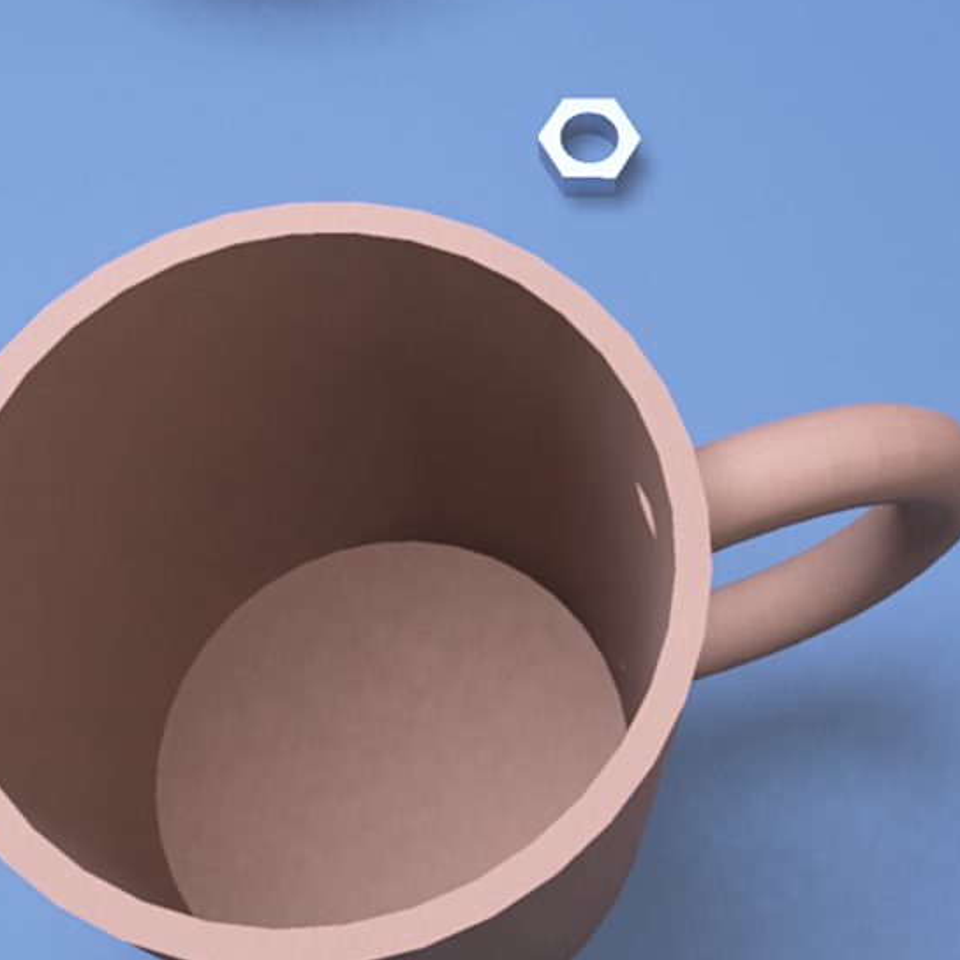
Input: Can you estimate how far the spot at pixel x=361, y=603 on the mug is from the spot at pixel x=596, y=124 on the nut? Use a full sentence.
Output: A string stretched from the spot at pixel x=596, y=124 on the nut to the spot at pixel x=361, y=603 on the mug would measure 7.9 cm.
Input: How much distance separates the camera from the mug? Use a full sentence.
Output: Seen from the camera, the mug lies at a depth of 24.7 cm.
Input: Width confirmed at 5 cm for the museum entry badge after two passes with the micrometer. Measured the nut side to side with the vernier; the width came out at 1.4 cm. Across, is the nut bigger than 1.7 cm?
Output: No
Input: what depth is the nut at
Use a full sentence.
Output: The nut sits 27.5 cm from the camera.
